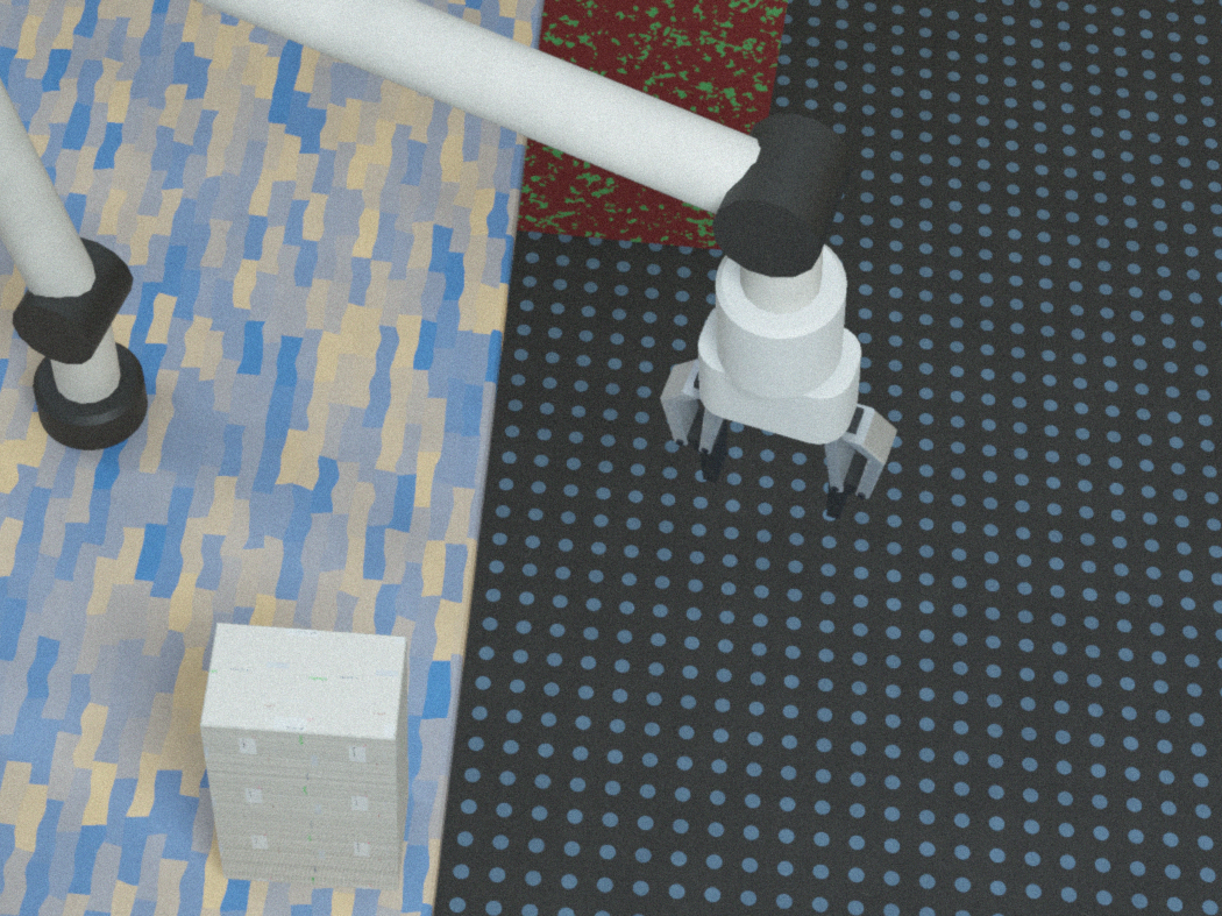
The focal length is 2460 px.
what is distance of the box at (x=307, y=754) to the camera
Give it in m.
1.27 m
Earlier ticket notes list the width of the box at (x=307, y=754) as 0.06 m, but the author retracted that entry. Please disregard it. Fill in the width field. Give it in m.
0.11 m
